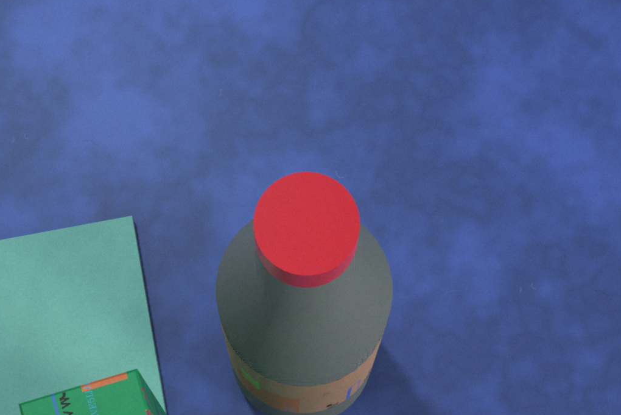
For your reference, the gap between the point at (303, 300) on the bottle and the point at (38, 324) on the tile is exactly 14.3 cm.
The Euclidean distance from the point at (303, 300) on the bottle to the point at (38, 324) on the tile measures 14.3 cm.
